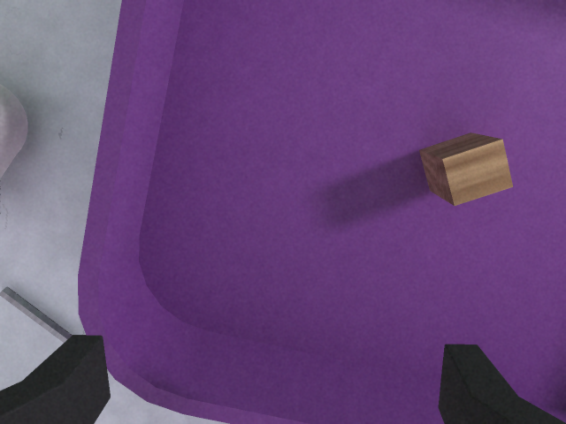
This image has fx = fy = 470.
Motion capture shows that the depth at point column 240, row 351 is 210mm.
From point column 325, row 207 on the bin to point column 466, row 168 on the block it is 61mm.
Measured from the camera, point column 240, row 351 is 210mm away.
